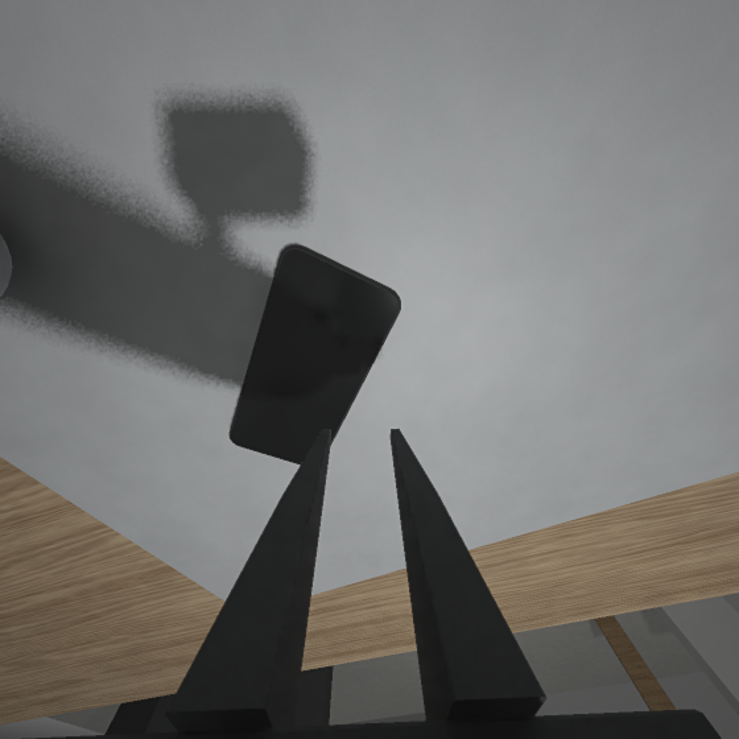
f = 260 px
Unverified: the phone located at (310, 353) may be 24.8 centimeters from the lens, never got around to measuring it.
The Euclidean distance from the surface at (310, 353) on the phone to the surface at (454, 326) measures 8.9 centimeters.
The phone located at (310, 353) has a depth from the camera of 15.5 centimeters.
